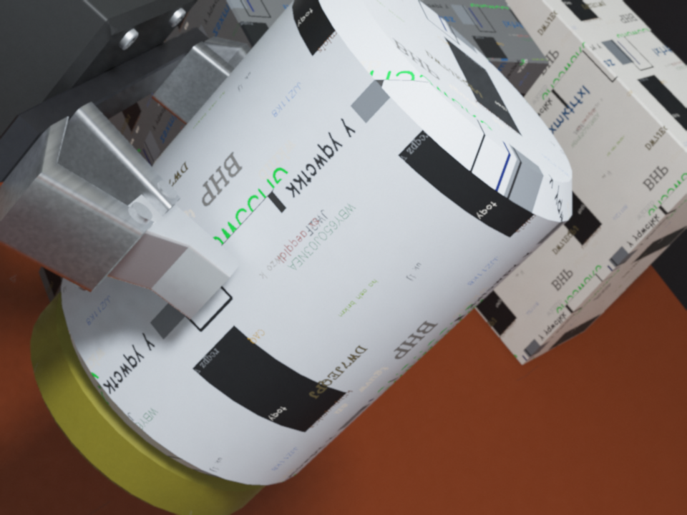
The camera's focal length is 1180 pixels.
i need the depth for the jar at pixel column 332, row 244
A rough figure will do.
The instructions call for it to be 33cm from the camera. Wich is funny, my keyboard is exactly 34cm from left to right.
roughly 24cm
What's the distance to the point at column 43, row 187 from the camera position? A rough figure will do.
roughly 21cm
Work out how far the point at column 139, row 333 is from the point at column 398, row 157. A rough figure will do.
roughly 7cm
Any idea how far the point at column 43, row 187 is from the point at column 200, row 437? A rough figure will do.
roughly 8cm
